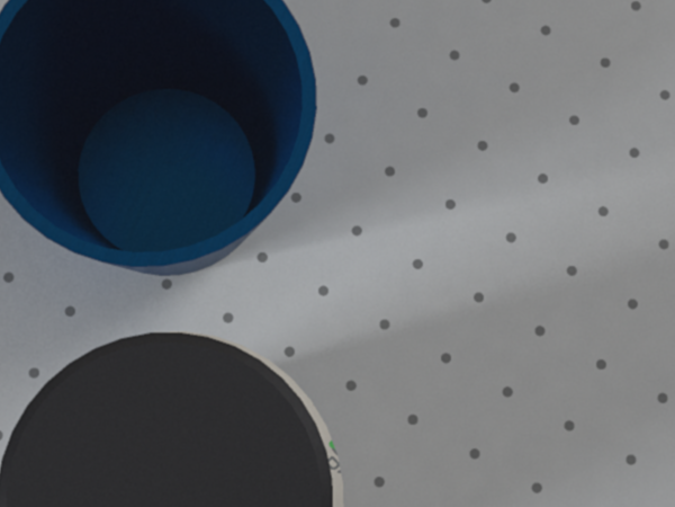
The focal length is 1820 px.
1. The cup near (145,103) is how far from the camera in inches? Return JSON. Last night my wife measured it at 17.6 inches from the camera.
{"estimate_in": 17.6}
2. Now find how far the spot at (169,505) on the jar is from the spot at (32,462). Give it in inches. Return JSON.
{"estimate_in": 0.9}
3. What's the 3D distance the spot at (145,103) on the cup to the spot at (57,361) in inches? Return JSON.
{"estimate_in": 2.6}
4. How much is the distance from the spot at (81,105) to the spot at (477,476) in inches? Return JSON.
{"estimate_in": 5.1}
